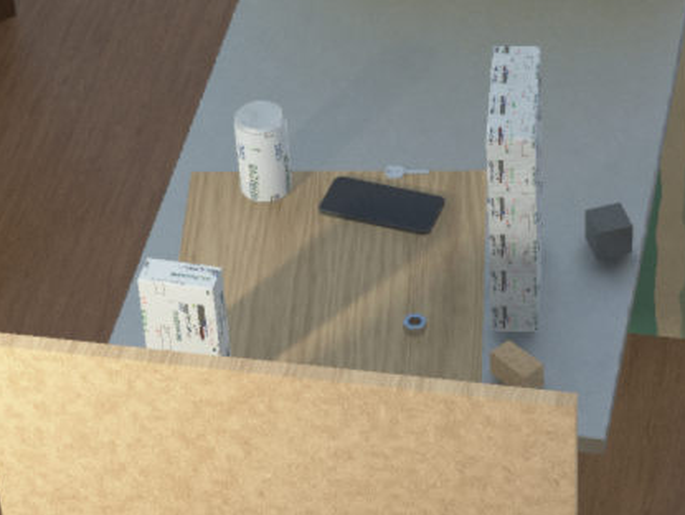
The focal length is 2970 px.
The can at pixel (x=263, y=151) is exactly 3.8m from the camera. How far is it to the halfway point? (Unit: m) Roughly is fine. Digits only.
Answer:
1.9
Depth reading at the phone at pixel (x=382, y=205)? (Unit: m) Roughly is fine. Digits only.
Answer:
3.8
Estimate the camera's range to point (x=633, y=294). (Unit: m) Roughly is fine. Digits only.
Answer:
3.7
